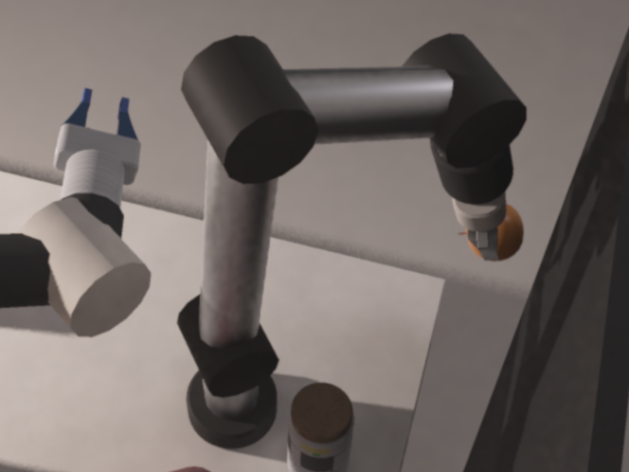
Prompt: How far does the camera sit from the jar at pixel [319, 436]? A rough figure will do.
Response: 105 cm

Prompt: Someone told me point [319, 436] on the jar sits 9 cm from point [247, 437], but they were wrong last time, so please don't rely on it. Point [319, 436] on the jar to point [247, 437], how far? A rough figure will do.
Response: 15 cm

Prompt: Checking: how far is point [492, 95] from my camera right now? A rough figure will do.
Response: 86 cm

